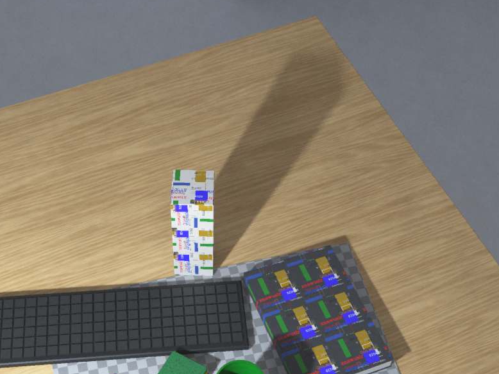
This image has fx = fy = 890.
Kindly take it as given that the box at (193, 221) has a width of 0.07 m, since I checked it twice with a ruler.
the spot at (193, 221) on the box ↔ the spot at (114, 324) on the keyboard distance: 0.23 m
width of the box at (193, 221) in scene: 0.07 m
